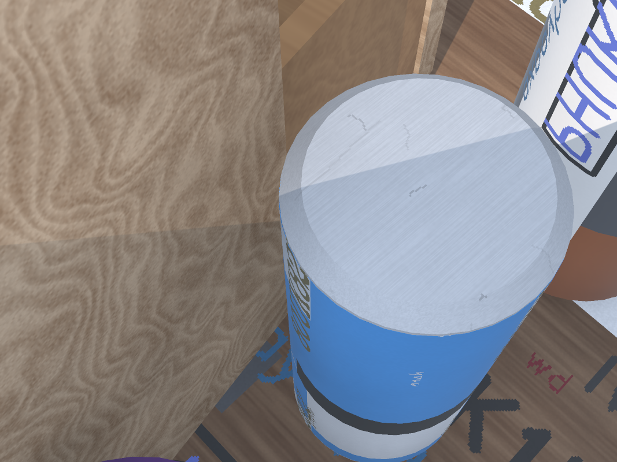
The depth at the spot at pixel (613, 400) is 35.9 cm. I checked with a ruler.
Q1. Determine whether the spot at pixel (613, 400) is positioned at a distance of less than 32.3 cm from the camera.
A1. No

